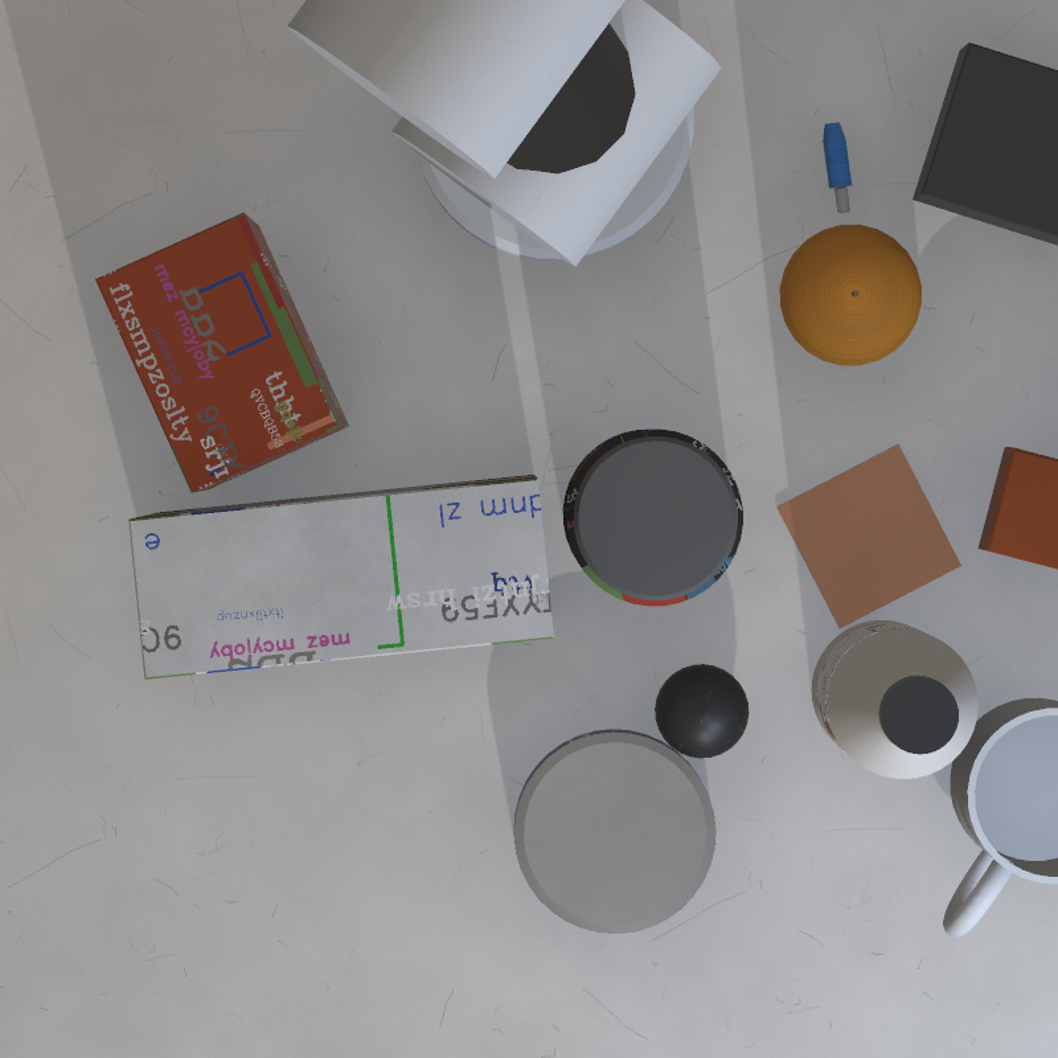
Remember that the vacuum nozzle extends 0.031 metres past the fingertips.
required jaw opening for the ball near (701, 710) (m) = 0.04
